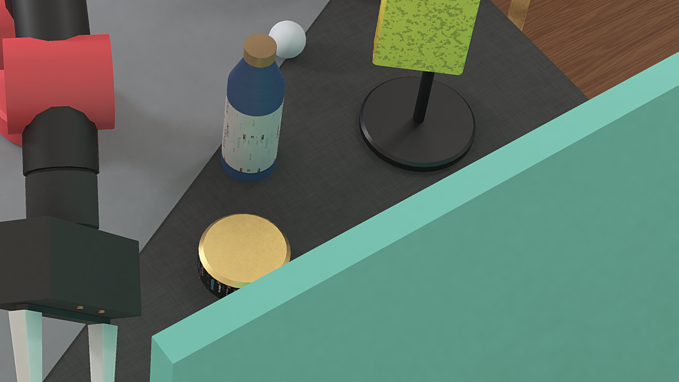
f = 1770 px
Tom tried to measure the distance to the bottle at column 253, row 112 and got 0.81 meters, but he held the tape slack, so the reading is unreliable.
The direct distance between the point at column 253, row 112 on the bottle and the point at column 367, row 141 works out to 0.16 meters.
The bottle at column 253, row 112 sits 1.63 meters from the camera.
